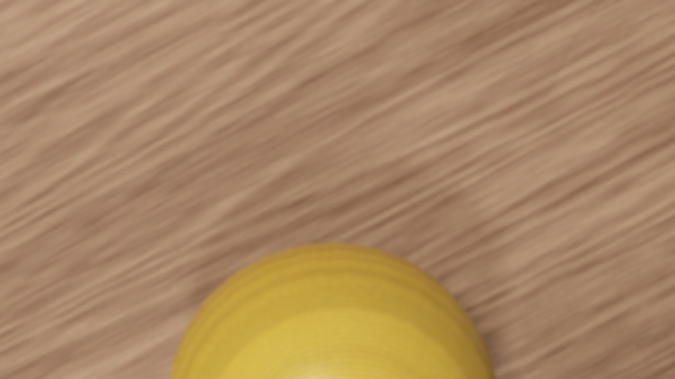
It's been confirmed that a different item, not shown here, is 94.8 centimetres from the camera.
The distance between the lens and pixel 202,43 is 21.2 centimetres.
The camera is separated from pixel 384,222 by 22.1 centimetres.
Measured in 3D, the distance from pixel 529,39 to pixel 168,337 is 8.3 centimetres.
